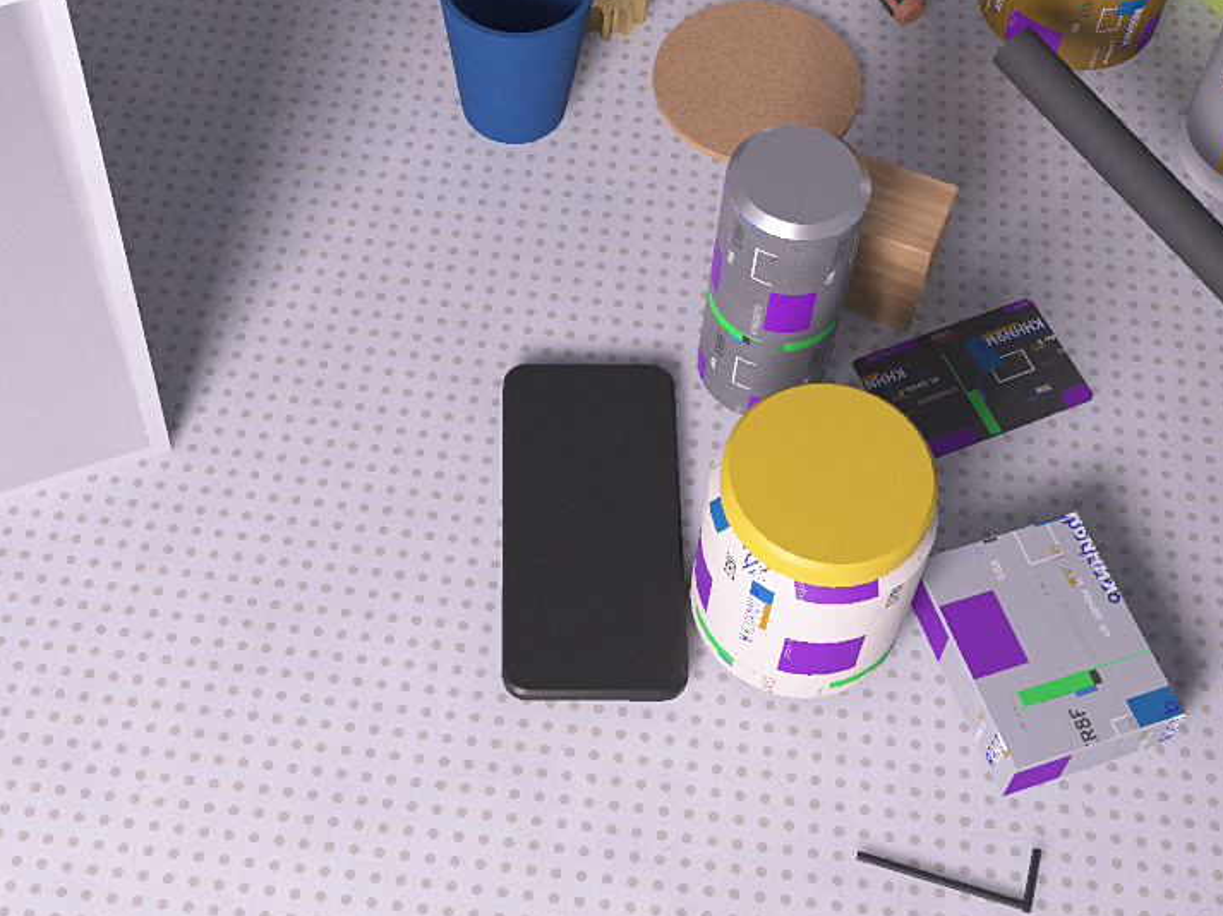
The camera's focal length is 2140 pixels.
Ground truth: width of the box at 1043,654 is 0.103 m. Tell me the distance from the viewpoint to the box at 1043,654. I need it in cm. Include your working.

Physical span = 10.3 cm (as stated)
Endpoints: (954, 692), (1130, 610)
Span in the image = √((1130 - 954)² + (692 - 610)²) = 194 px
Depth = focal length · physical span / span in the image = 2140 · 10.3 / 194 = 113.6 cm
